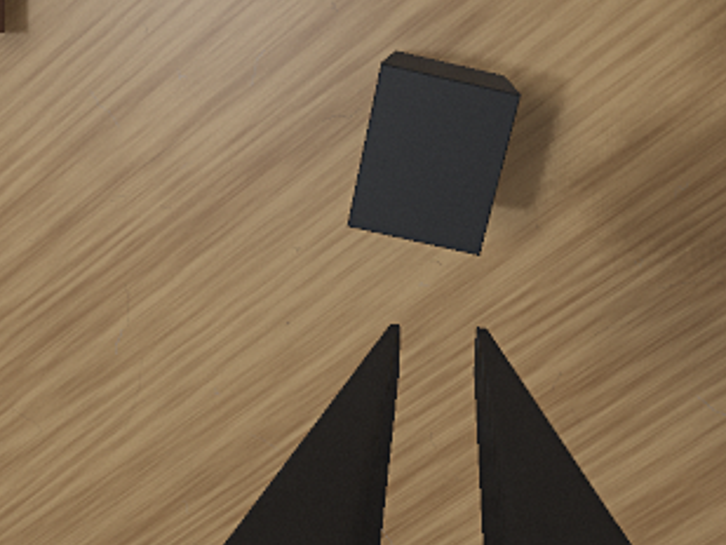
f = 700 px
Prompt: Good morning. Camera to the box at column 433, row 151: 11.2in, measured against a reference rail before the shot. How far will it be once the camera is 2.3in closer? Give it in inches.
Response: 8.9in

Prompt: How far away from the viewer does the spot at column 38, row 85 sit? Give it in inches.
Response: 15in

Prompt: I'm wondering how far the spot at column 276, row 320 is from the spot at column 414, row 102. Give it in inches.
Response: 7.1in

